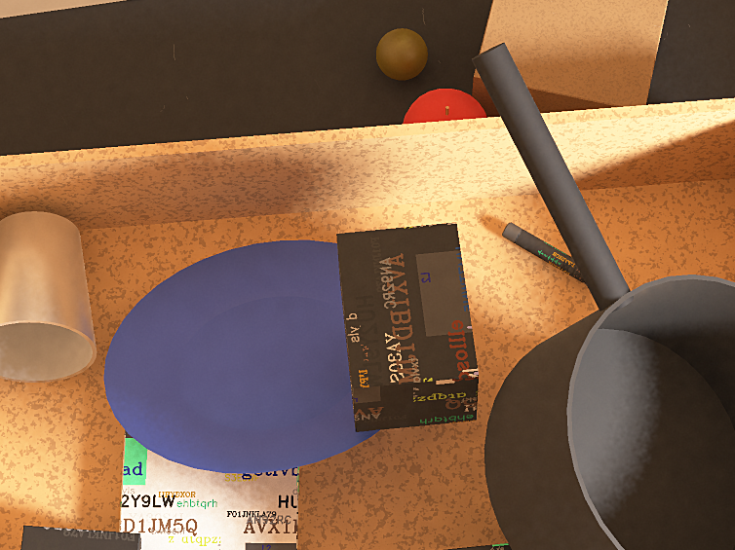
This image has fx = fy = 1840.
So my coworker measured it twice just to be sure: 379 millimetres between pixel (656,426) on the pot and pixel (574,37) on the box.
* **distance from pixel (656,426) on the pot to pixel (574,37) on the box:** 379 millimetres.
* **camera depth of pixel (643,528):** 1424 millimetres.
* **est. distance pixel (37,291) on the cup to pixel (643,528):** 532 millimetres.
